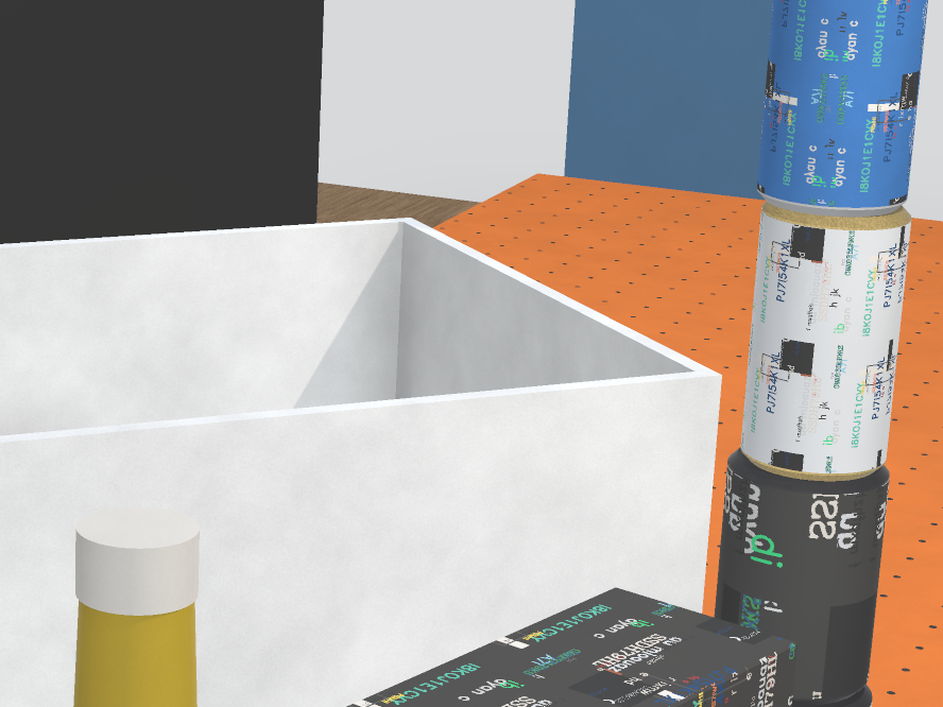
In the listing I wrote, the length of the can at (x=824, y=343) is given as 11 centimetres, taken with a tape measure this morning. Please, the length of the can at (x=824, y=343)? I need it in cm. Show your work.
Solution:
True span ≈ 11.0 cm (from the question)
So the length is 11.0 cm.
